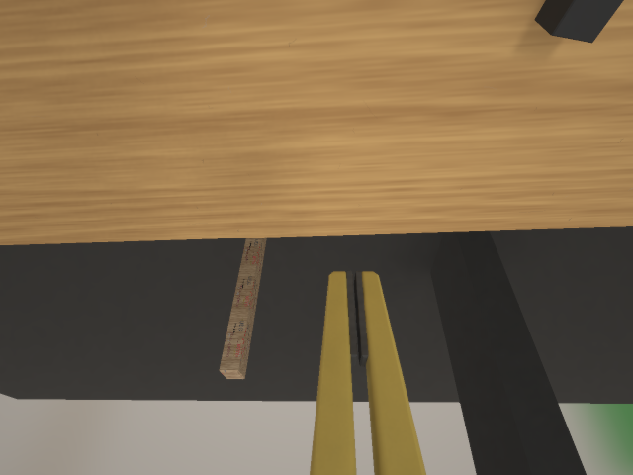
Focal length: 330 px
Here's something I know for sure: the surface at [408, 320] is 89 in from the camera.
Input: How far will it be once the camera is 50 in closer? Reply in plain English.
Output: Going by the figure you gave, it's 39 in.
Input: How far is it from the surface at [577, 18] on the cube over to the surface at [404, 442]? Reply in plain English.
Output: 6.5 in
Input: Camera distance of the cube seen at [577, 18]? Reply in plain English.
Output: That's 5.1 in.
